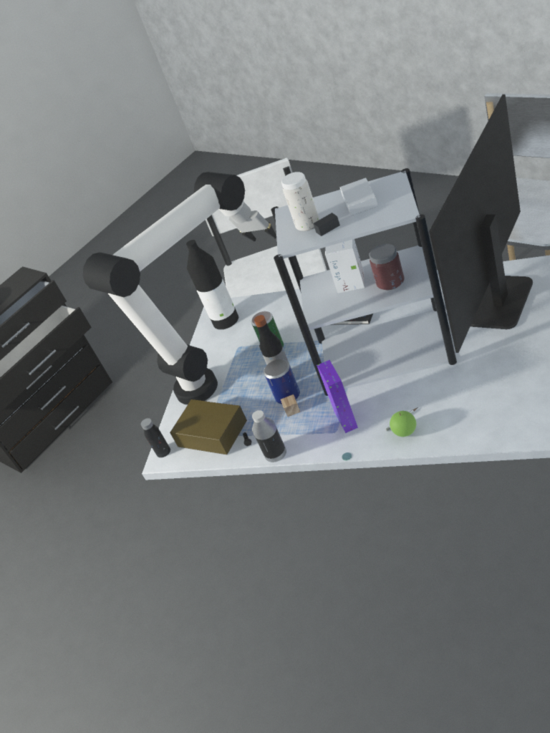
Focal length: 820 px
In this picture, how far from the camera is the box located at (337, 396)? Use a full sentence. The camera depth at the box located at (337, 396) is 204 centimeters.
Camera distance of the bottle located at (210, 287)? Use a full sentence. The distance from the camera to the bottle located at (210, 287) is 251 centimeters.
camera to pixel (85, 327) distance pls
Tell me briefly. The depth of pixel (85, 327) is 371 centimeters.
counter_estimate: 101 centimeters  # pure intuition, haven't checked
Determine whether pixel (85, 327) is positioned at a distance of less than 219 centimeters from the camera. no
